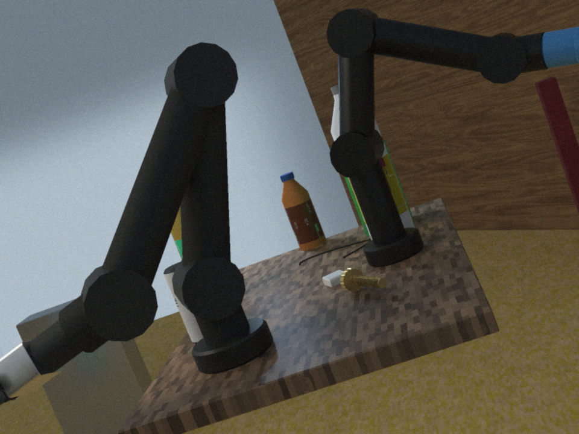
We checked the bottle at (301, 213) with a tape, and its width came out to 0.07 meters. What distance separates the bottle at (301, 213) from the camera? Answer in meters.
2.07
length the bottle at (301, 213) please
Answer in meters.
0.2
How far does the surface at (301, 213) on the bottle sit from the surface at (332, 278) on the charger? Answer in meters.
0.47
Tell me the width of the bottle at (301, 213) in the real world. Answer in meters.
0.07
